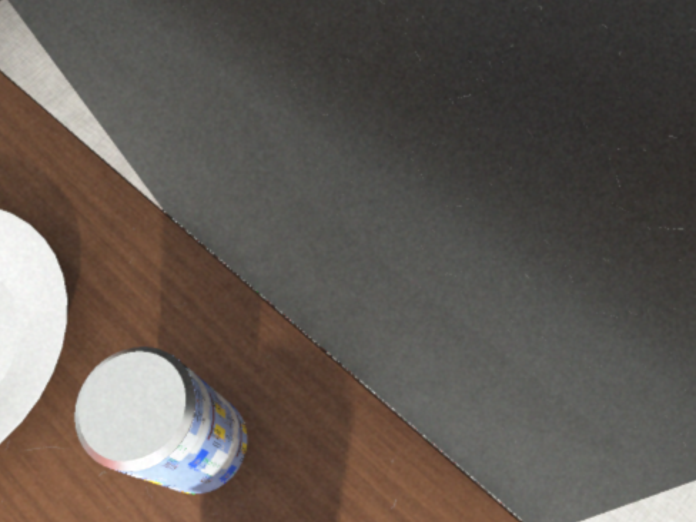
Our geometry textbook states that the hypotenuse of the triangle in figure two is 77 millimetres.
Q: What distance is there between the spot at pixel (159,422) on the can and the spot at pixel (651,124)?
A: 265 millimetres.
